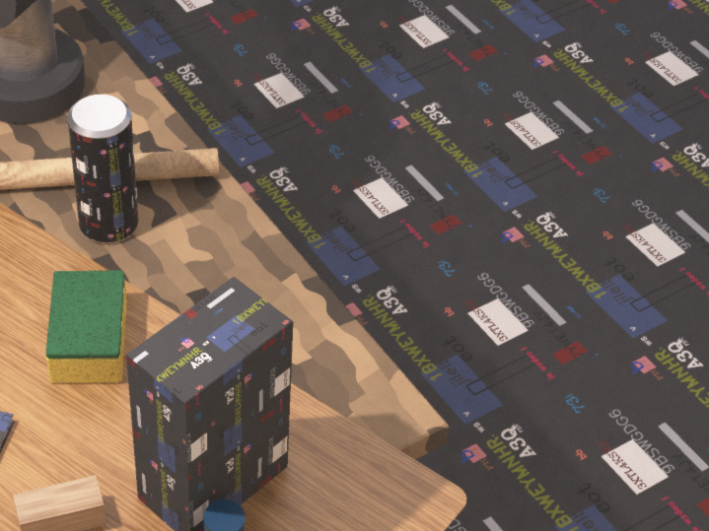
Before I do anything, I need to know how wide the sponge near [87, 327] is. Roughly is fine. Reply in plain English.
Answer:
It's about 6 cm across.
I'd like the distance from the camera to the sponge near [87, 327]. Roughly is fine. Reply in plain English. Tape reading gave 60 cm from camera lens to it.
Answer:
The camera is 60 cm from the sponge near [87, 327].
